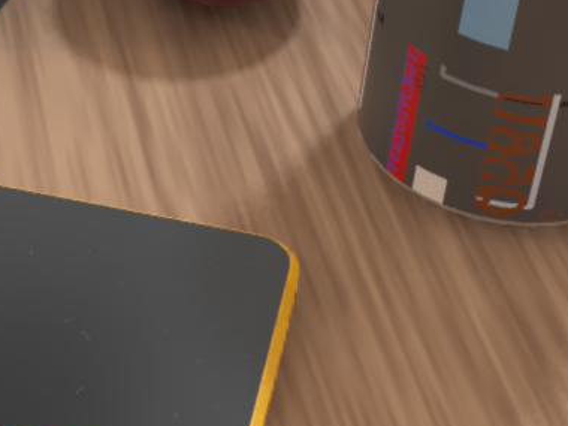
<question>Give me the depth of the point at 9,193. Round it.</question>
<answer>about 13 in</answer>
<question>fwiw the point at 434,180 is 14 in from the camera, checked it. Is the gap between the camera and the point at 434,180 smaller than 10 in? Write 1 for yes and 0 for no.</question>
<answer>0</answer>
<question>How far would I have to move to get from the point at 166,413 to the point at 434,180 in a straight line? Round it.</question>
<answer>about 3 in</answer>
